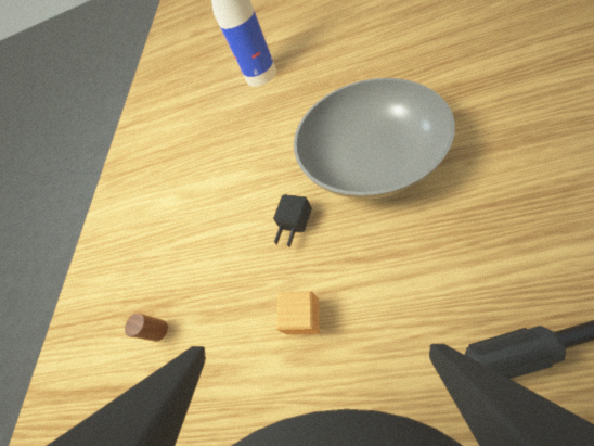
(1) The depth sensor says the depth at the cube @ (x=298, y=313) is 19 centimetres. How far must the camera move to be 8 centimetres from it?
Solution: That would be 11 centimetres.
